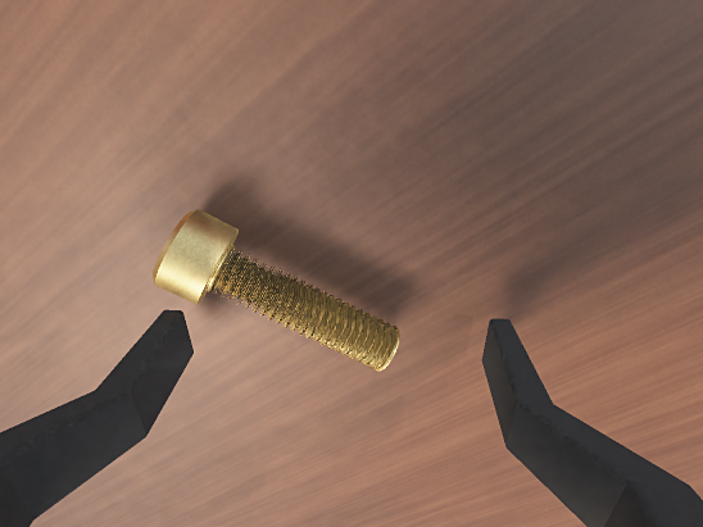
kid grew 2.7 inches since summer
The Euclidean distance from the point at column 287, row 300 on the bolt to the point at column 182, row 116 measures 1.7 inches.
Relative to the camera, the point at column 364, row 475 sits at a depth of 5.8 inches.
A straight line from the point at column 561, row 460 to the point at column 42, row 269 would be 4.9 inches long.
